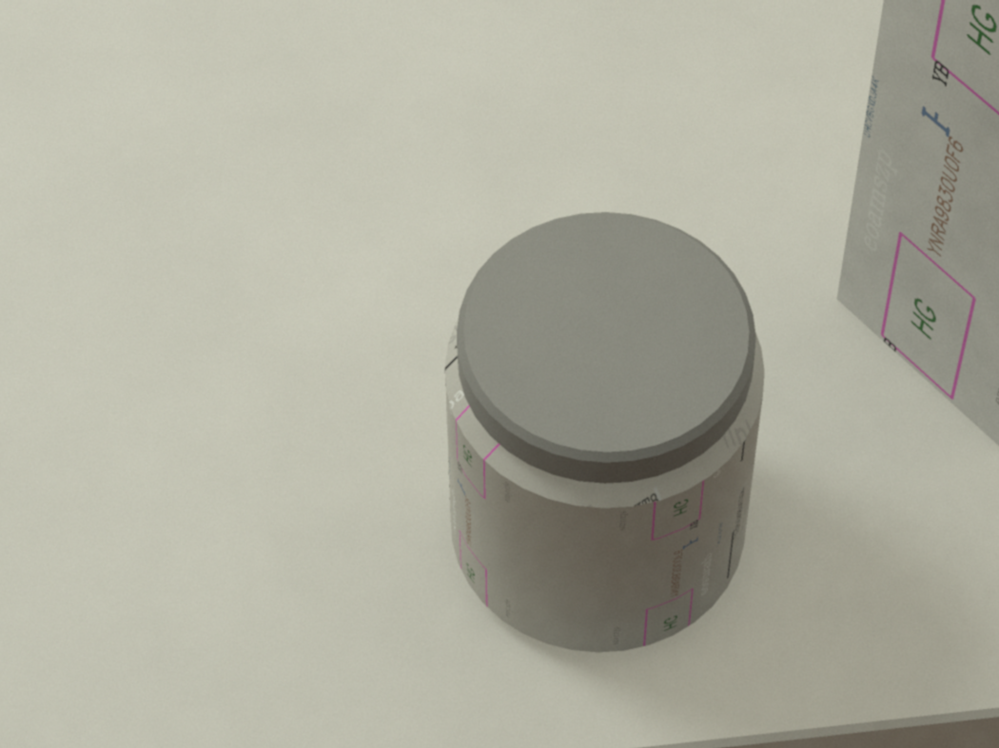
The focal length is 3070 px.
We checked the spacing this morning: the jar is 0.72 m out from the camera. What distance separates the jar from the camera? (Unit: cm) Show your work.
Depth = 72.0 cm, as given
So the depth is 72.0 cm.
